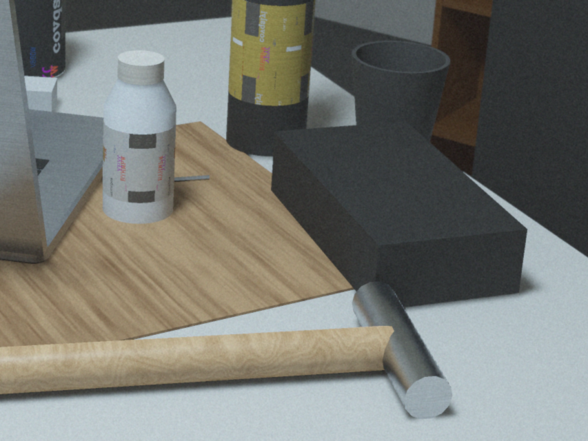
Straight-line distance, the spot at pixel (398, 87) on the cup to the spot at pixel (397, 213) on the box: 17.2 cm.
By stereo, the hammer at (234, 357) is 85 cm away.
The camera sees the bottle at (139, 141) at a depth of 101.2 cm.
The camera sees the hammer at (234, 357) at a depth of 85 cm.
